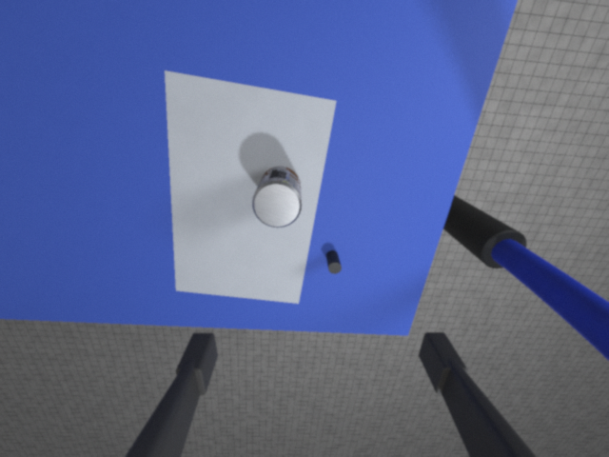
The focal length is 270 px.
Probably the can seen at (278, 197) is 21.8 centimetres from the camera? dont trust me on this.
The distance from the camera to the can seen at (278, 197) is 38.9 centimetres.
